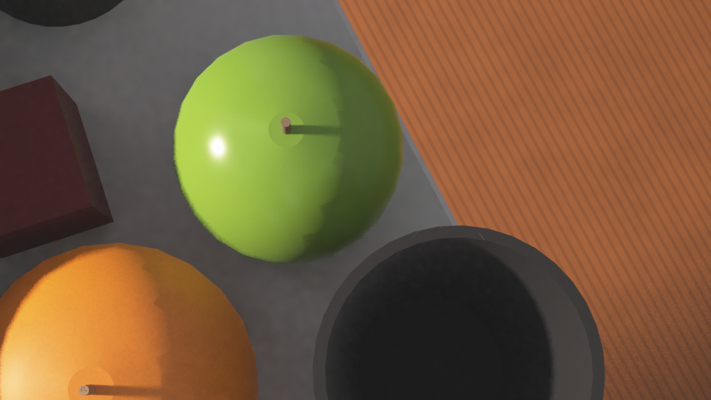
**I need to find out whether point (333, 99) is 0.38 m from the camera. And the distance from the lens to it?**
about 0.33 m

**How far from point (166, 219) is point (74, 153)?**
about 0.046 m

